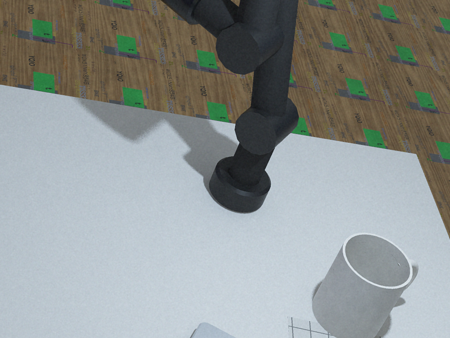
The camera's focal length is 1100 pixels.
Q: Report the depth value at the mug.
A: about 124 cm
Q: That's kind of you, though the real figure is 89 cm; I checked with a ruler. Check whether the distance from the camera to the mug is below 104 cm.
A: yes
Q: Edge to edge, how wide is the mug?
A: about 6 cm
